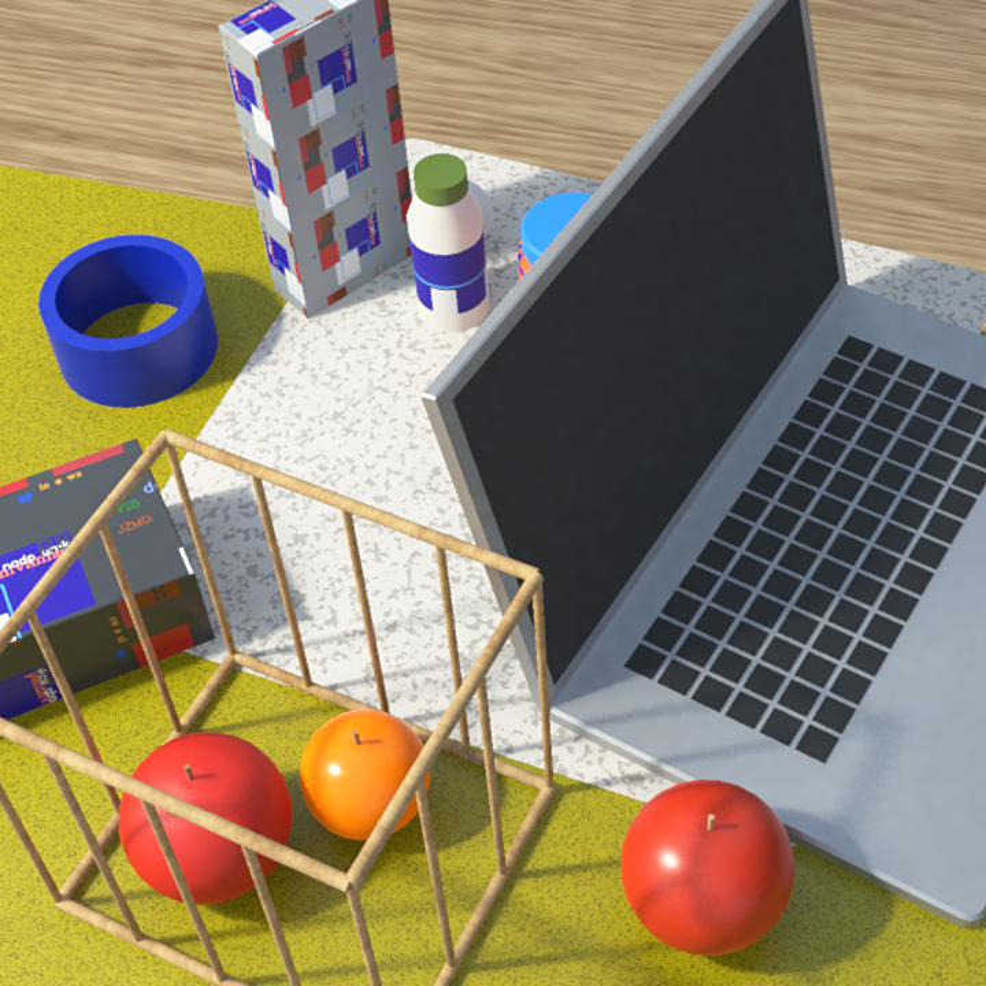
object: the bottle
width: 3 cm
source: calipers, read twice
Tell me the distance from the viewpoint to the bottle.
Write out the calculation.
Physical span = 3.0 cm, as given
Edge pixels: (411, 246), (483, 239)
Span in pixels = sqrt((483 - 411)**2 + (246 - 239)**2) = 72 px
Focal length ~ 1770 px
Depth = focal length * physical span / span in pixels = 1770 * 3.0 / 72 = 73.8 cm
